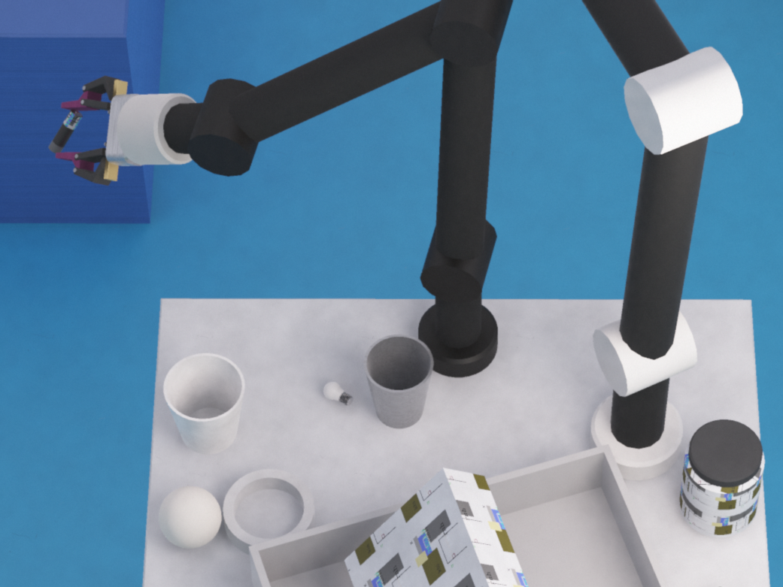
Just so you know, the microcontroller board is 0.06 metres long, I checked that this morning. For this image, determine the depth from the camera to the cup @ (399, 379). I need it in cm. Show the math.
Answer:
Real size ≈ 10.5 cm
Edges: (398, 334), (398, 428)
Size in the image = 428 − 334 = 94 px
Focal length ≈ 3150 px
Distance from the camera = focal length × real size / size in the image = 3150 × 10.5 / 94 = 351.9 cm
